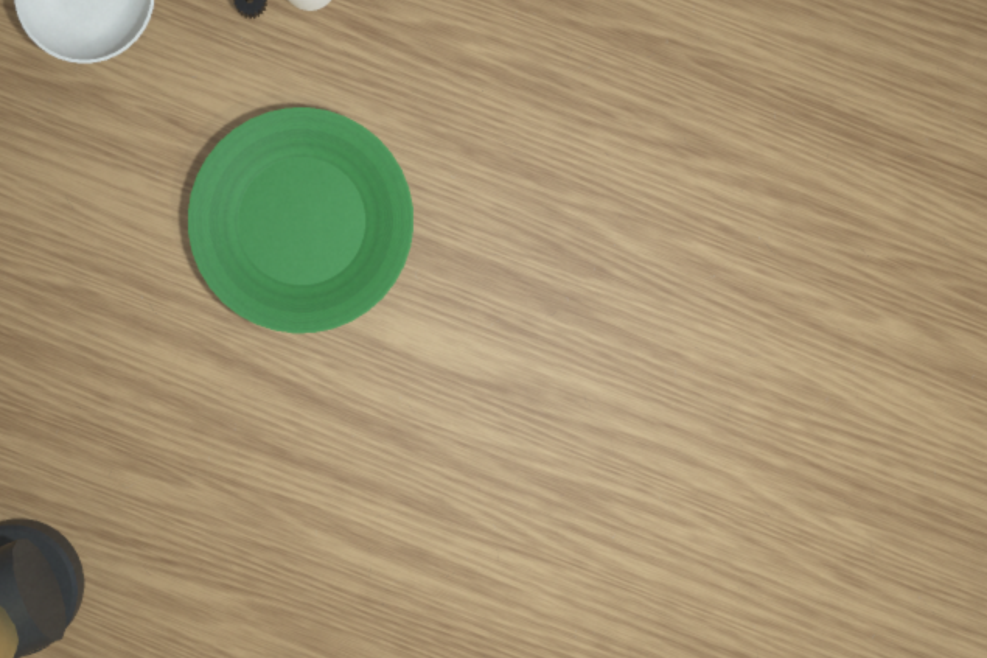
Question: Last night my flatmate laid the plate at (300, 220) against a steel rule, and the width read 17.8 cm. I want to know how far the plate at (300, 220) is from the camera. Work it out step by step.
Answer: Physical size = 17.8 cm (given)
Edges: (188, 220), (412, 220)
Size in pixels = 412 - 188 = 224 px
Focal length ≈ 1150 px
Distance from the camera = focal length × physical size / size in pixels = 1150 × 17.8 / 224 = 91.4 cm
